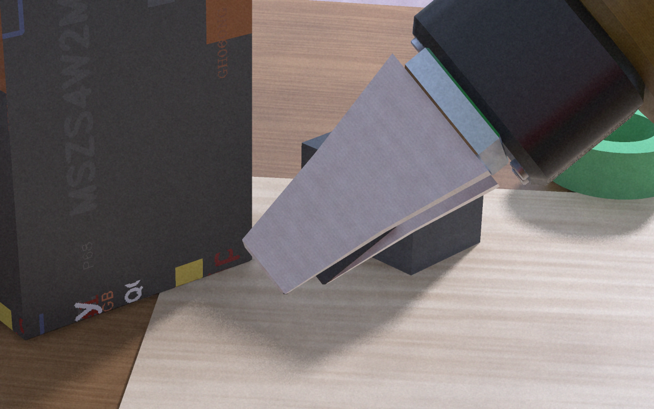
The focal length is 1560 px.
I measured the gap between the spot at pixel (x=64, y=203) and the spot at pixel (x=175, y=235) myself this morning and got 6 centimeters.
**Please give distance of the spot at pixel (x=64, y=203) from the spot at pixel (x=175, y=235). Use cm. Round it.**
6 centimeters

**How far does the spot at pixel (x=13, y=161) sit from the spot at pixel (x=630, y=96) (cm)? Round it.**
27 centimeters

